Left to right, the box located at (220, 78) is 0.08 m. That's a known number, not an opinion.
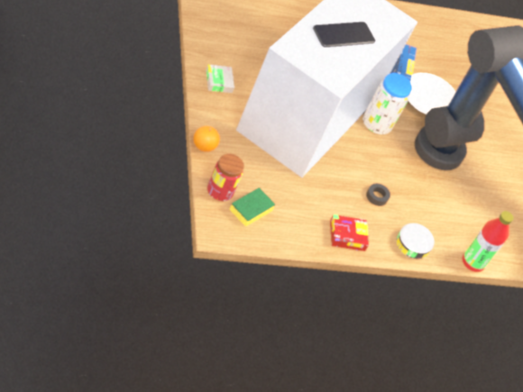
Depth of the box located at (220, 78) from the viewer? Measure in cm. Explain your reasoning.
Physical size: about 8.0 cm (your figure)
Edge pixels: (207, 78), (233, 78)
Size in pixels = 233 - 207 = 26 px
Focal length: about 1190 px
Distance = focal length * physical size / size in pixels = 1190 * 8.0 / 26 = 366.2 cm
